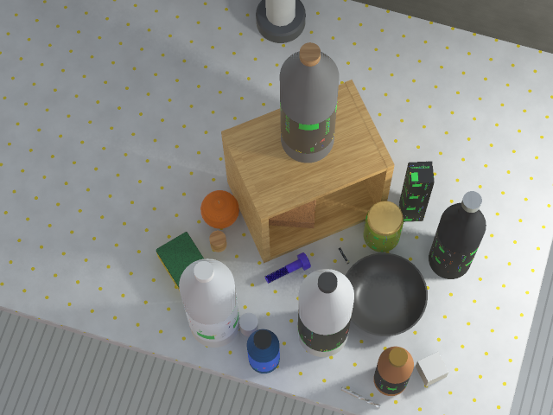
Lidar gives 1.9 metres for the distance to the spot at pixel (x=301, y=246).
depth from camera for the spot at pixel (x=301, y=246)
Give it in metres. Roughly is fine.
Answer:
1.9 metres
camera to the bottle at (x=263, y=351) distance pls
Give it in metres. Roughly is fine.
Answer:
1.7 metres
